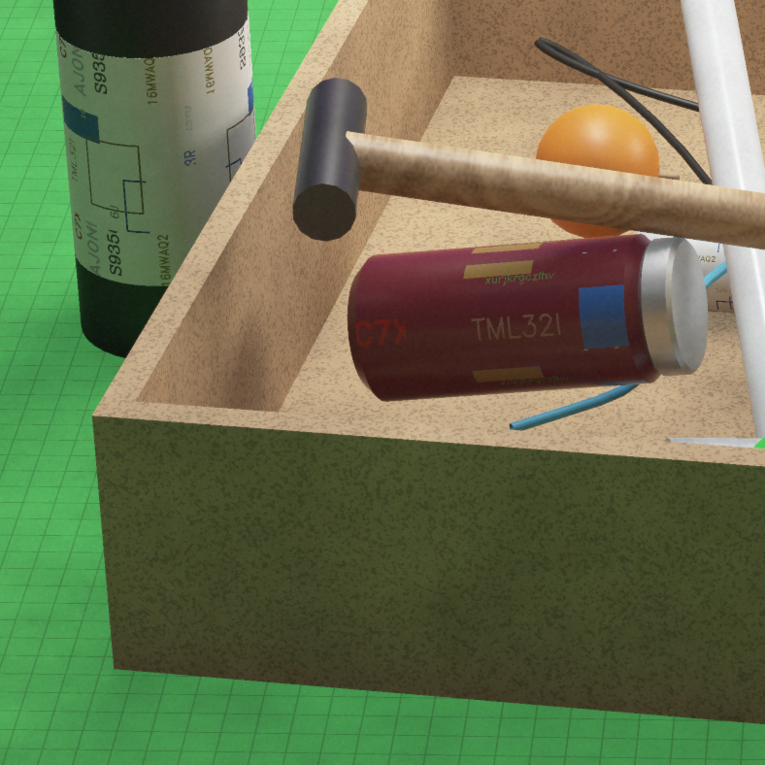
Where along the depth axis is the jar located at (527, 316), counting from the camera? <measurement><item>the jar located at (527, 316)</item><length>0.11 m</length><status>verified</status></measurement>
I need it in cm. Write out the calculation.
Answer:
Real size: about 11.0 cm (as stated)
Endpoints: (347, 329), (707, 304)
Apparent size = sqrt((707 - 347)^2 + (329 - 304)^2) = 361 px
Focal length: about 4590 px
Depth = focal length * real size / apparent size = 4590 * 11.0 / 361 = 139.9 cm
